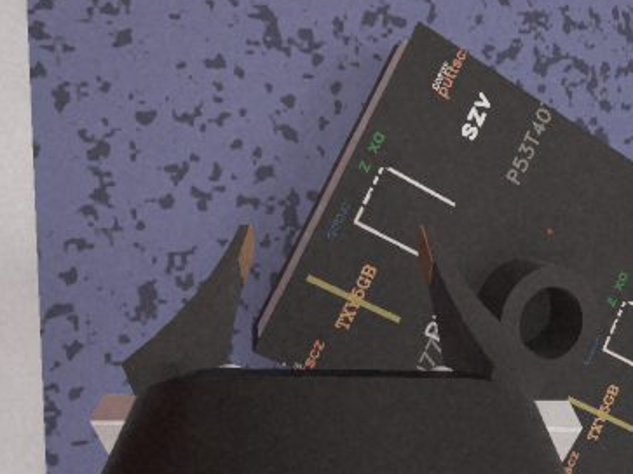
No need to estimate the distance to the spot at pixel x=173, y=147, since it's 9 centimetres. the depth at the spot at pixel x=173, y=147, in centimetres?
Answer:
9 centimeters
